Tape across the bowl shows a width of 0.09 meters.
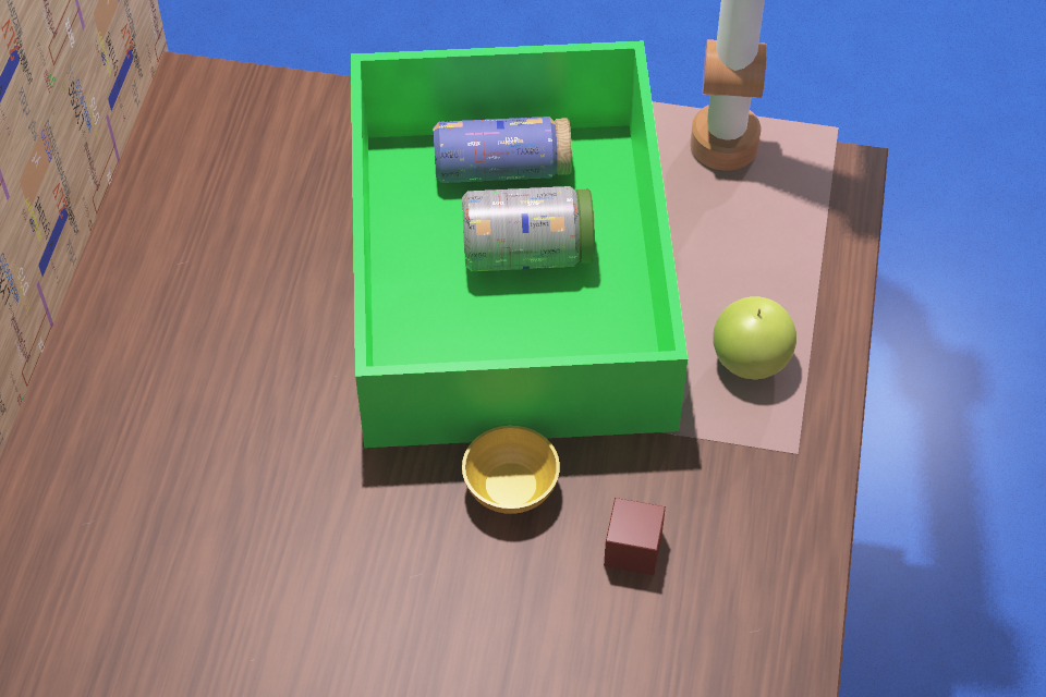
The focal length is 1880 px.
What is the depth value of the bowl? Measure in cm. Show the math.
Actual span ≈ 9.0 cm (as stated)
Edges: (462, 469), (558, 469)
Apparent span = 558 − 462 = 96 px
Distance = focal length × actual span ÷ apparent span = 1880 × 9.0 ÷ 96 = 176.2 cm
